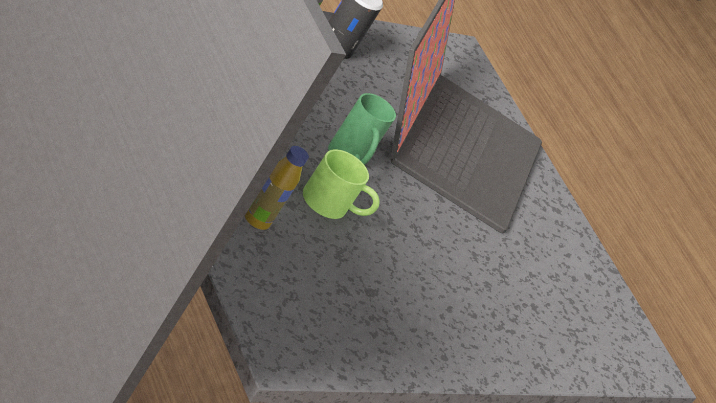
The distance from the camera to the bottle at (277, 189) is 2.67 m.
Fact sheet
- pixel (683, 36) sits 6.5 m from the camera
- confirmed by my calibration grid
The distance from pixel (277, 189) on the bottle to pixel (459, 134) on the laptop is 0.63 m.
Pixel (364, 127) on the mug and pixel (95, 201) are 0.67 m apart.
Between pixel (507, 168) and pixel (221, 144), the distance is 1.17 m.
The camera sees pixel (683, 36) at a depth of 6.5 m.
